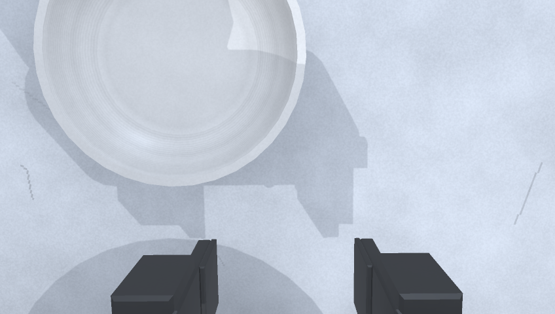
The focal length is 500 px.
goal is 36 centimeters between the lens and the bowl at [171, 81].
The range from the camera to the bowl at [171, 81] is 19 centimeters.
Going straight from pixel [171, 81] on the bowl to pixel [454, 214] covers 12 centimeters.
